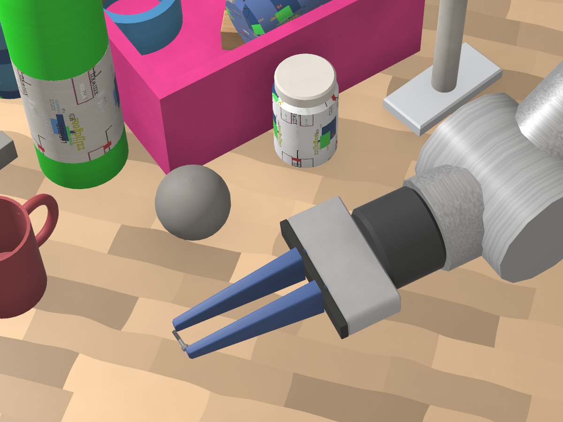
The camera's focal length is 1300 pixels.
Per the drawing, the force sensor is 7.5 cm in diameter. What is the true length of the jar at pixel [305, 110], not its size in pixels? ~11.2 cm
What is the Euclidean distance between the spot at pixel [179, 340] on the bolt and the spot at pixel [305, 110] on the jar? ~33.2 cm
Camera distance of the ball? ~115.3 cm
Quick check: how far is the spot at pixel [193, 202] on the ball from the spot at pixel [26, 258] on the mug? ~15.4 cm
